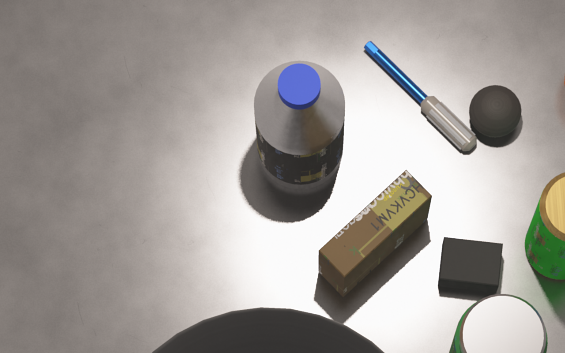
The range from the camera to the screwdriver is 1.87 m.
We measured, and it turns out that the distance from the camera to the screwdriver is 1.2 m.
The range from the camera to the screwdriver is 1.2 m.
